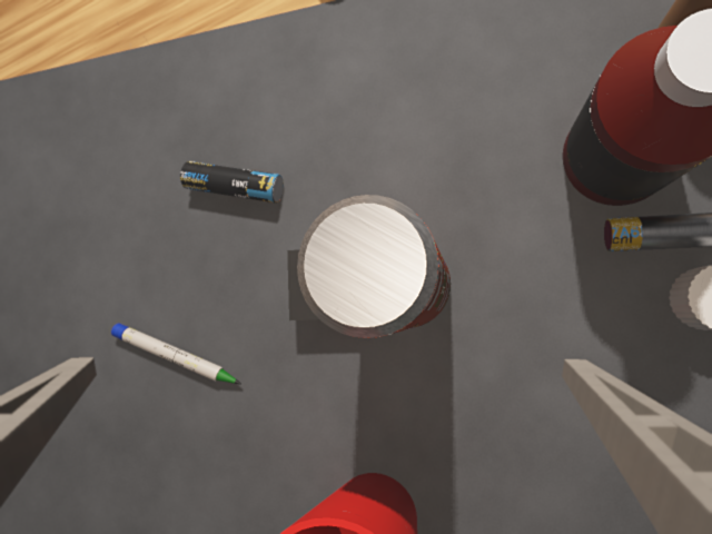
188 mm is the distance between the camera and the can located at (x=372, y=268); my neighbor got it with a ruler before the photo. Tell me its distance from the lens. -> 188 mm
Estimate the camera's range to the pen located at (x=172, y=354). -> 339 mm
